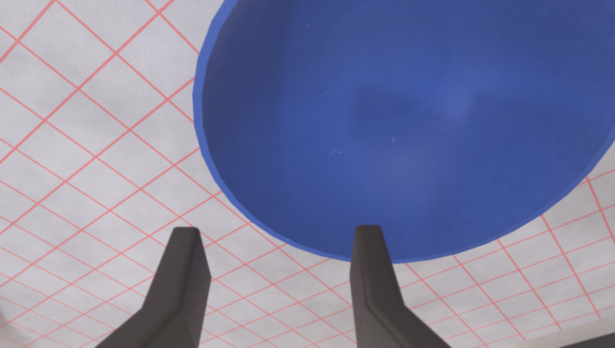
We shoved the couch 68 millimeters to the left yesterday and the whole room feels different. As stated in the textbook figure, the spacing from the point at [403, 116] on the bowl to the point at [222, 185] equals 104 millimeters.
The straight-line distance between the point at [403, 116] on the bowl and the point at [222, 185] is 104 millimeters.
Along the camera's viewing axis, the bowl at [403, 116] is 218 millimeters out.
